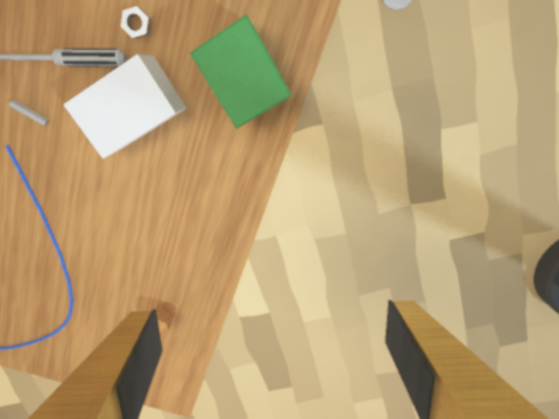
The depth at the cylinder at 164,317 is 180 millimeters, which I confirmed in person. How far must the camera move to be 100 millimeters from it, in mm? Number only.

80

